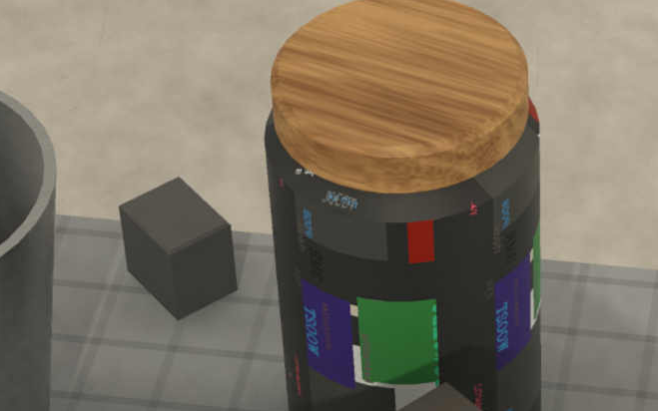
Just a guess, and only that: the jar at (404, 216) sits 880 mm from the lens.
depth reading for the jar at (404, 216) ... 682 mm
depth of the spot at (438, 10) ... 711 mm
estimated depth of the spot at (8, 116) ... 738 mm
